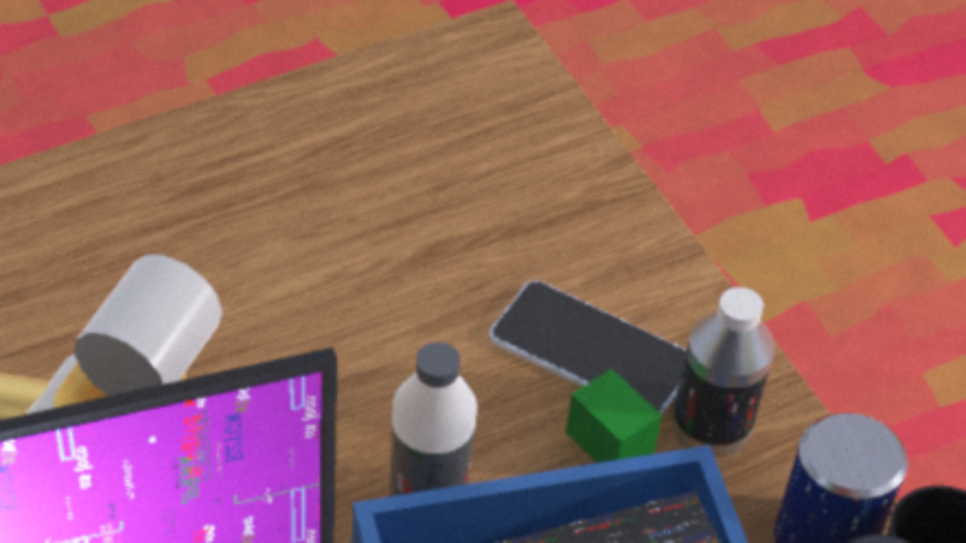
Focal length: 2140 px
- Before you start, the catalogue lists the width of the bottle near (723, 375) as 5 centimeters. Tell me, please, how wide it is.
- 5 centimeters
